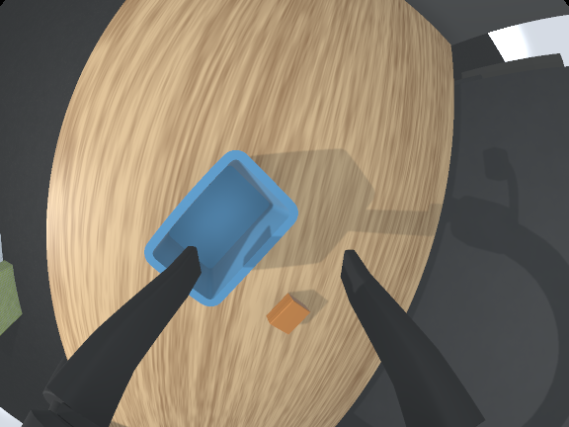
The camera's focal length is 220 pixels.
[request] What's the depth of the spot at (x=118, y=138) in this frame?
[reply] Close to 16.7 centimeters.
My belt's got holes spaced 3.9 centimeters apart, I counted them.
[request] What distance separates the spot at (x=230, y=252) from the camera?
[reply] Around 20.7 centimeters.
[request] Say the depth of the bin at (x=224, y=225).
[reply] The bin at (x=224, y=225) sits about 21.3 centimeters away.
